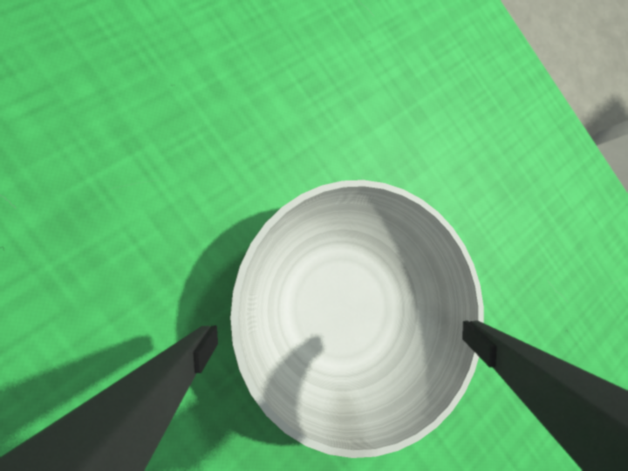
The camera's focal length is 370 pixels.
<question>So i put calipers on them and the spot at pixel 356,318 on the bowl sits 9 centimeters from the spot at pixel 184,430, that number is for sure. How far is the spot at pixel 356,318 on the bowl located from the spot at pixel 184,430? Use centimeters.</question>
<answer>9 centimeters</answer>
